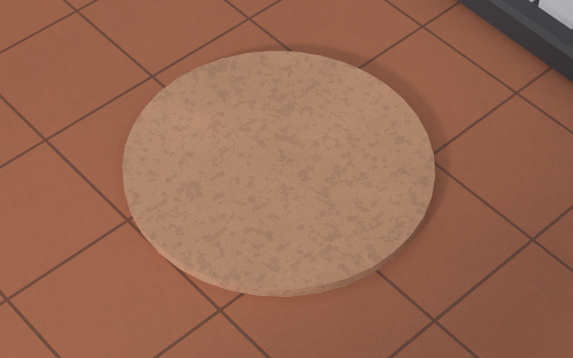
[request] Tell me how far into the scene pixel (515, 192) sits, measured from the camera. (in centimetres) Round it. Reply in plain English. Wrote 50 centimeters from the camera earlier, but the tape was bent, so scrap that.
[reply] Maybe 38 centimeters.
